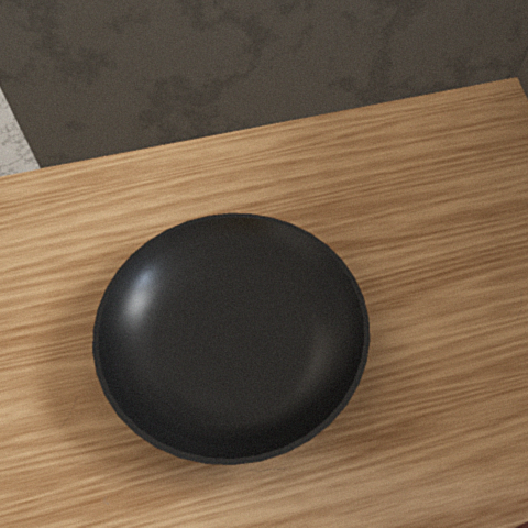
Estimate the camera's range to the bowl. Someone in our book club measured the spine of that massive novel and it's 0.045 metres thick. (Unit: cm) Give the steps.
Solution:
Physical size ≈ 14.2 cm
Opposite edges: (92, 339), (370, 339)
Apparent size = 370 - 92 = 278 px
Focal length ≈ 610 px
Distance = focal length · physical size / apparent size = 610 · 14.2 / 278 = 31.2 cm
